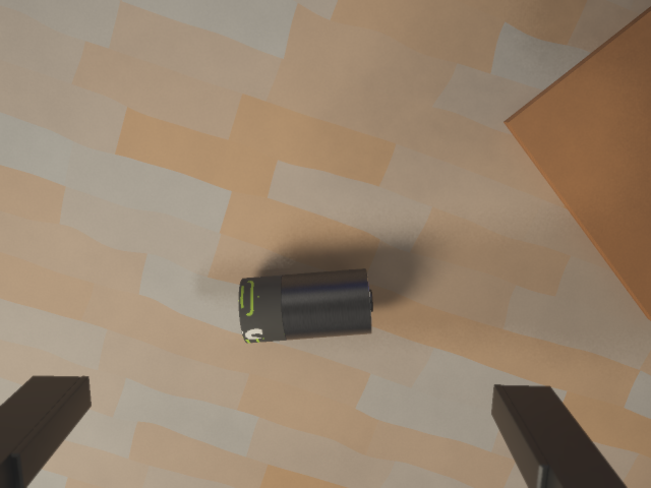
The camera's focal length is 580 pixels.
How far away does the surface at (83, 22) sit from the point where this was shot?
Approximately 0.22 meters.
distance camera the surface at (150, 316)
Approximately 0.247 meters.
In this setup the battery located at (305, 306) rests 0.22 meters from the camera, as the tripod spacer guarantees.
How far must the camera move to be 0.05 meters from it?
0.17 meters.
